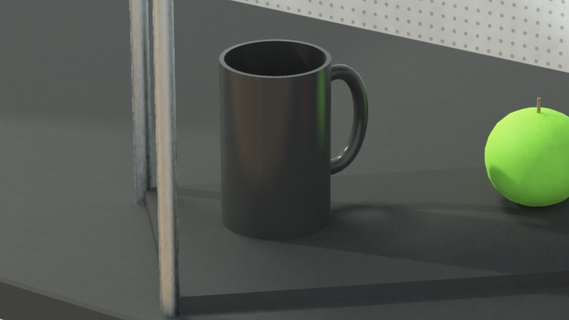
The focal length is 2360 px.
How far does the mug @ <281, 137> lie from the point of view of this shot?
1.5 metres
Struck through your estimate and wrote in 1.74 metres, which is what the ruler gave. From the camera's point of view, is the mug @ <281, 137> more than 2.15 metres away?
Nope
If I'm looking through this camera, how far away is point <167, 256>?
1.66 metres
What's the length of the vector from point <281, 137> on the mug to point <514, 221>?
0.2 metres
